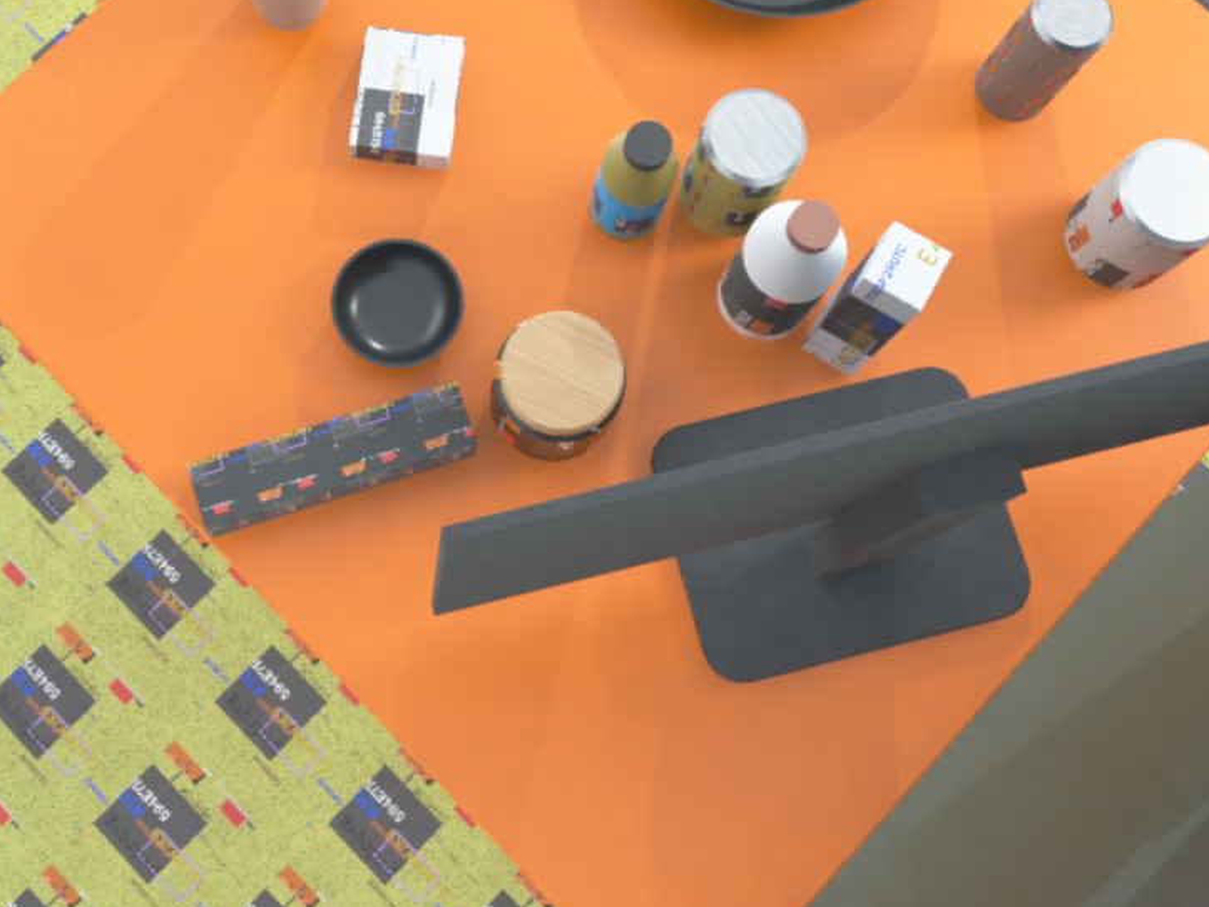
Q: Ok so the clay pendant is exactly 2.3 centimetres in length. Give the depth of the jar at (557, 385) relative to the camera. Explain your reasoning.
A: Physical size ≈ 8.3 cm
Edge pixels: (490, 386), (624, 386)
Size in the image = 624 - 490 = 134 px
Focal length ≈ 1840 px
Distance from the camera = focal length × physical size / size in the image = 1840 × 8.3 / 134 = 114.0 cm
